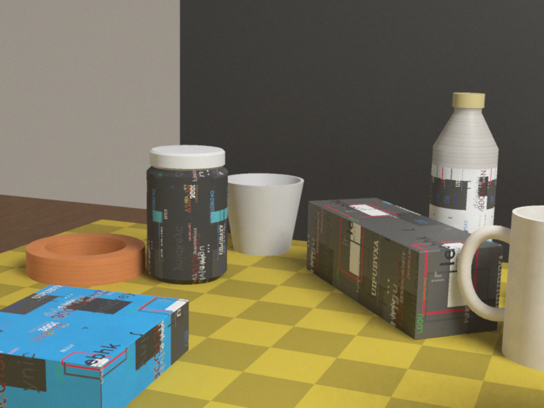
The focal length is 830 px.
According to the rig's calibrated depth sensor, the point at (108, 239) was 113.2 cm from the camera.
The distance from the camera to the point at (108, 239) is 113.2 cm.
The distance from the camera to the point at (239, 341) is 83.6 cm.
